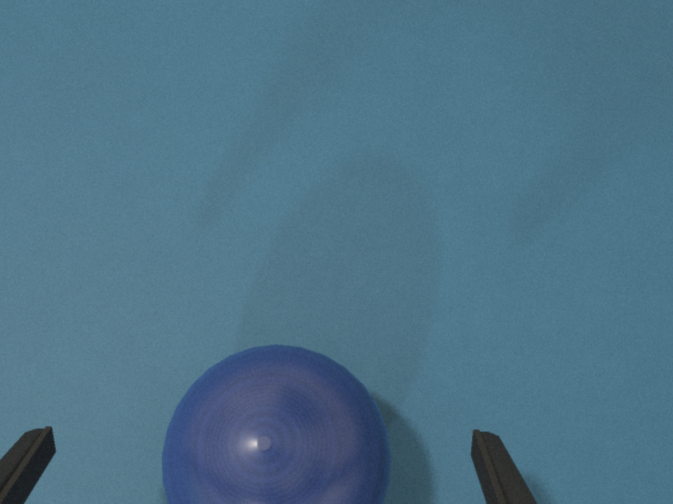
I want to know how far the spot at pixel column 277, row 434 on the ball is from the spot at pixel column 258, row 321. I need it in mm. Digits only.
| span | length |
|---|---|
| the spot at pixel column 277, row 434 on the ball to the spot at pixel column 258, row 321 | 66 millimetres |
66

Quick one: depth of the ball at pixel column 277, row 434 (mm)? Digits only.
126

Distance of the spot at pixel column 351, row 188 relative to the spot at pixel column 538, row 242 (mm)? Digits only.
59

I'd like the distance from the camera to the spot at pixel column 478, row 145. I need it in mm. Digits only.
212

